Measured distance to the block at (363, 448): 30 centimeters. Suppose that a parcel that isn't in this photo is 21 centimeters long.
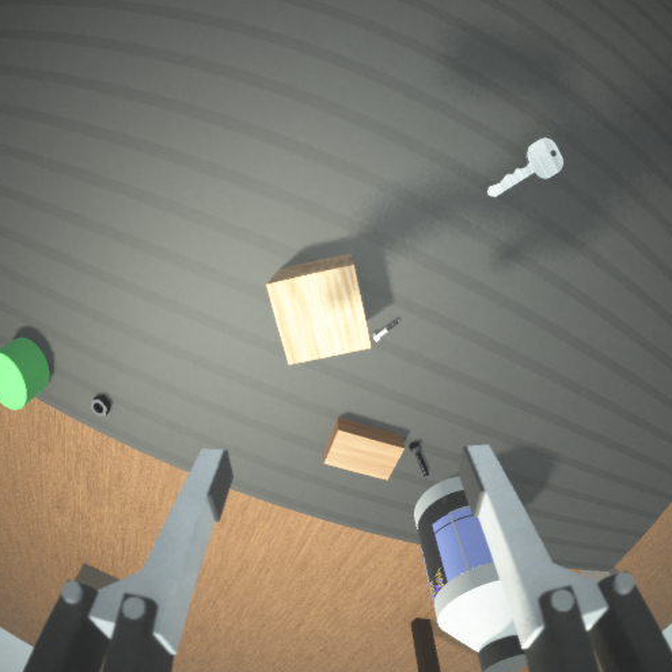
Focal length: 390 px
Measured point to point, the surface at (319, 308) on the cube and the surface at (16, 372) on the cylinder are 26.9 centimeters apart.
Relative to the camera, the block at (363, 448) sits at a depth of 30 centimeters.
